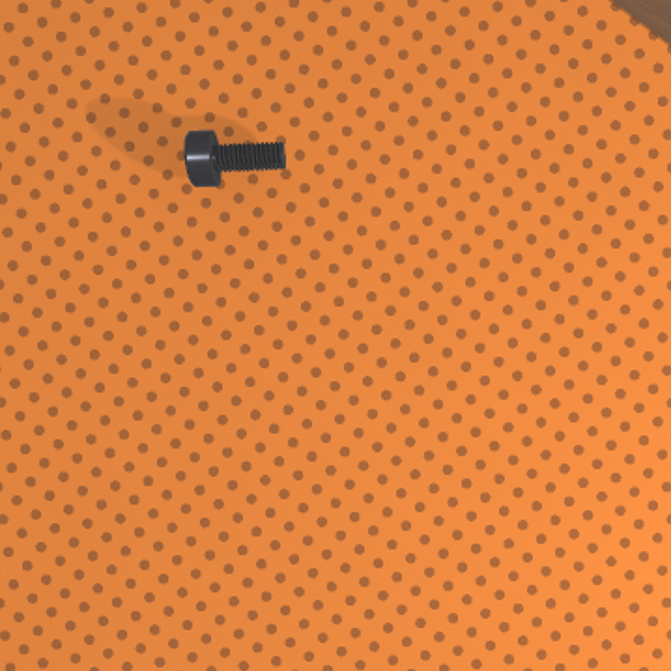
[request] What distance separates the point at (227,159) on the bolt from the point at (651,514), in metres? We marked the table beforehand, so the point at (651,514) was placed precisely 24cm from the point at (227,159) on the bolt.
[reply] 0.24 meters
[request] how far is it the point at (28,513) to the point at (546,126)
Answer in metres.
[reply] 0.285 meters
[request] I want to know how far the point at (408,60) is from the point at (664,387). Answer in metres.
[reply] 0.183 meters
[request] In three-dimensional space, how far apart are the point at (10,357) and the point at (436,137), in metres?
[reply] 0.211 meters
